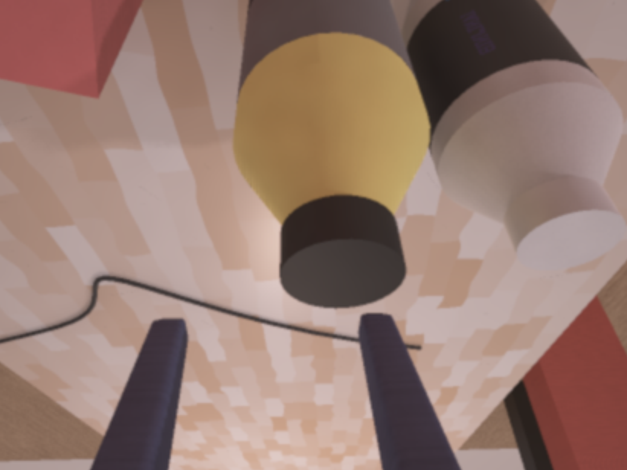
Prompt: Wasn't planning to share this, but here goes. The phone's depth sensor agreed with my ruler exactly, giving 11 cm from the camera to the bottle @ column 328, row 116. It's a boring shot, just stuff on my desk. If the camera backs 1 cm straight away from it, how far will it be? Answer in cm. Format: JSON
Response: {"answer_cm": 12}

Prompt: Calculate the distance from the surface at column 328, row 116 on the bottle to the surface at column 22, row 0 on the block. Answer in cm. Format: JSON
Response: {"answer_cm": 9.5}

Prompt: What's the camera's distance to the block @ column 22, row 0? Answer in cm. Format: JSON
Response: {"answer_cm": 12.2}

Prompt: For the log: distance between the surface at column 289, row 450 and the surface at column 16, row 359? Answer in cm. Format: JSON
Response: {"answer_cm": 52.2}

